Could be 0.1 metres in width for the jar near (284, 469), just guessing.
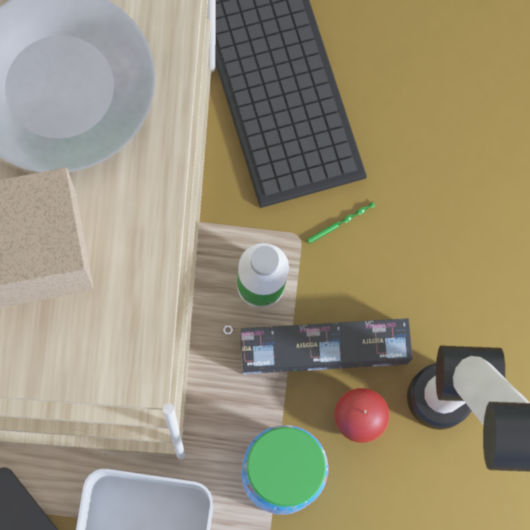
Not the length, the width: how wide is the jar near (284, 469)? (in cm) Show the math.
Depth ~ 143.0 cm
Opposite edges: (252, 501), (314, 438)
Size in pixels = sqrt((314 - 252)**2 + (501 - 438)**2) = 88 px
Focal length ~ 1370 px
True size = depth * size in pixels / focal length = 143.0 * 88 / 1370 = 9.2 cm
